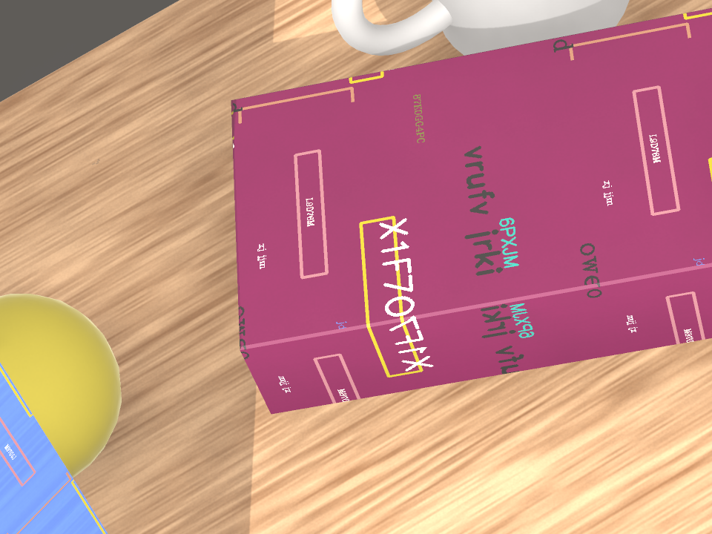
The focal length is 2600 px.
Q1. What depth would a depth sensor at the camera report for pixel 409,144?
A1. 806 millimetres

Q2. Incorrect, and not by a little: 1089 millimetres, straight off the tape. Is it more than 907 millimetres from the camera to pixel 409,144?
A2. Yes

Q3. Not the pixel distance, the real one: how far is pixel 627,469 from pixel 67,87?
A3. 348 millimetres

